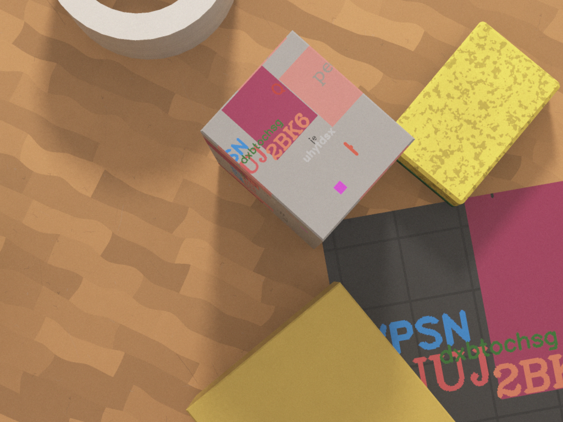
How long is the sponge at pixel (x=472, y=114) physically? 9.1 centimeters
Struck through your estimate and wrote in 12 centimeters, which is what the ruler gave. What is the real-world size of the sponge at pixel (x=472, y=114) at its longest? 12 centimeters
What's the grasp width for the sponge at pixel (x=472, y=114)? 7.6 centimeters
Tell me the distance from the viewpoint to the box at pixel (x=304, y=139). 59.1 centimeters
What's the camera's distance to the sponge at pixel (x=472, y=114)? 73.3 centimeters
